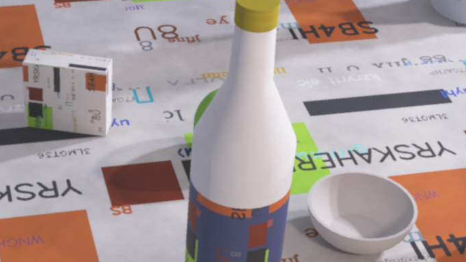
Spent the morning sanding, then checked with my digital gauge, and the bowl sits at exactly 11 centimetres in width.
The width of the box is 10 centimetres.
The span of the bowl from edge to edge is 11 centimetres.
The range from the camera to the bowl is 121 centimetres.
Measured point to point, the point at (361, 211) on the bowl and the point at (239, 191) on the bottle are 31 centimetres apart.
